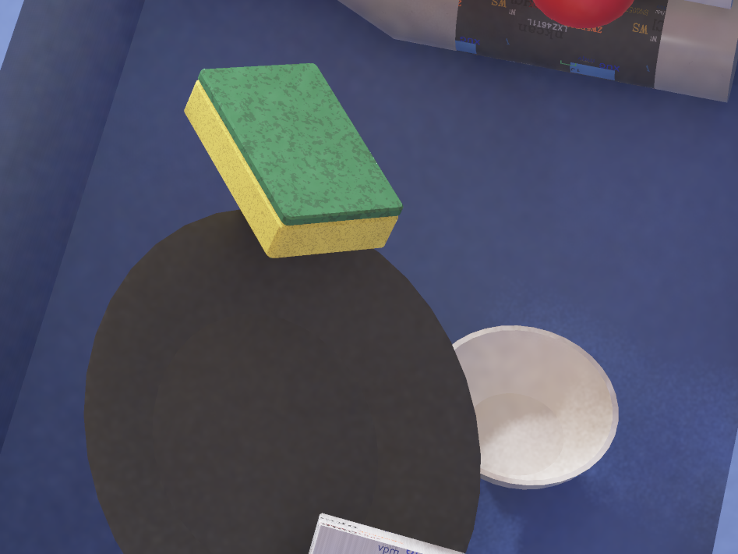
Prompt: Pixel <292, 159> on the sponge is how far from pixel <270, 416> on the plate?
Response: ~0.12 meters

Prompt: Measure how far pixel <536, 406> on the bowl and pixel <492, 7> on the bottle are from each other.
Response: ~0.22 meters

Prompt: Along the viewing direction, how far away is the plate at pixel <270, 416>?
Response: ~1.47 meters

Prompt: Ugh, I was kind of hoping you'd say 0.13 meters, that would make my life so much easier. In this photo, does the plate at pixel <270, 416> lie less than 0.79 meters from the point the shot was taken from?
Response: No

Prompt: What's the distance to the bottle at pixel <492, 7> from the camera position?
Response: ~1.63 meters

